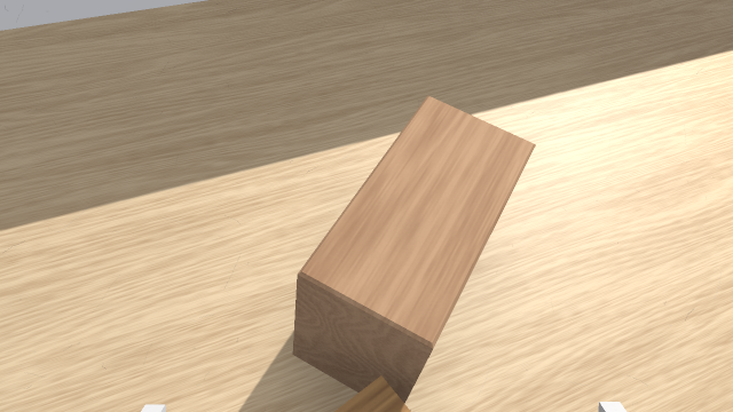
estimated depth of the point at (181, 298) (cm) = 30.8
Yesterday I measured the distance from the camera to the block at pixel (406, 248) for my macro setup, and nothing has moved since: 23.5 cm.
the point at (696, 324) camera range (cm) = 32.3
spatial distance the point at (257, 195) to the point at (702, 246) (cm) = 26.5
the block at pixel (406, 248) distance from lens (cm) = 23.5
